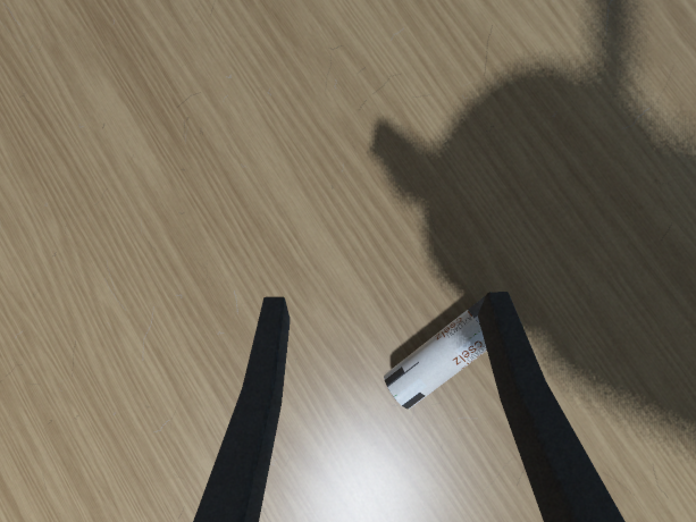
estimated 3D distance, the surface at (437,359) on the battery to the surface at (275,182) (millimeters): 133
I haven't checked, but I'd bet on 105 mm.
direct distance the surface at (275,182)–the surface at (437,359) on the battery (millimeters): 133
